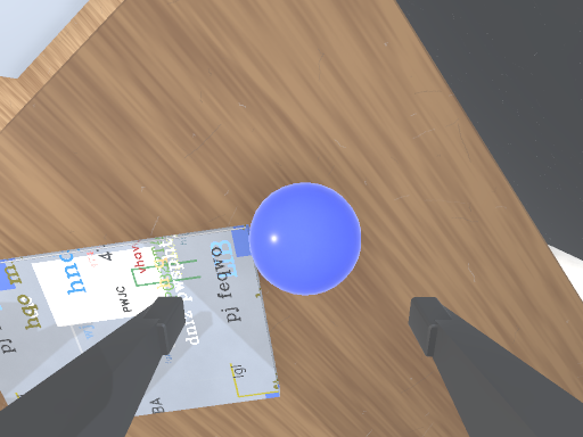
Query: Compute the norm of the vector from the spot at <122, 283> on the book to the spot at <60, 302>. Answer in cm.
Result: 4.7 cm.
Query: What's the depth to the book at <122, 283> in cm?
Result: 22.5 cm.
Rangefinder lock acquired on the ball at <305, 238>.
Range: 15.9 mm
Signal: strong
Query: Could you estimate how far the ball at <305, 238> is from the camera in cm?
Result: That 15.9 mm doesn't fit this picture. I'd estimate 15.9 cm.
